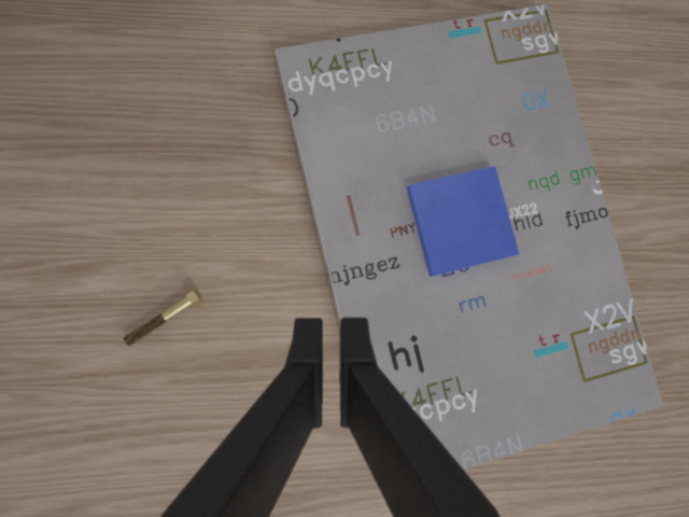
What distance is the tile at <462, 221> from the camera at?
about 24.7 centimetres

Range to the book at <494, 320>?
about 25 centimetres

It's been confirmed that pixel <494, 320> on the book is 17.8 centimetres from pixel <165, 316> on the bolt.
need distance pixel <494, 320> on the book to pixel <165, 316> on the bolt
17.8 centimetres

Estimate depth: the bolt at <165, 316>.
about 23.3 centimetres

